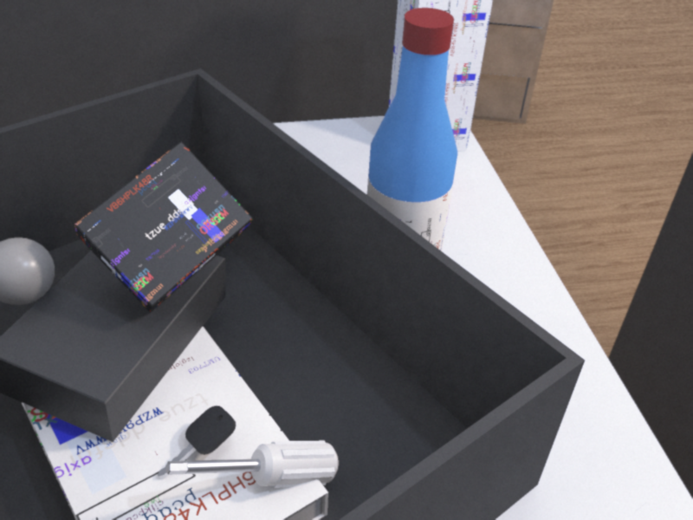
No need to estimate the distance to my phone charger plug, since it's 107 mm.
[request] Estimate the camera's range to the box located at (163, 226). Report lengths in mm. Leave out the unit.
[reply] 461
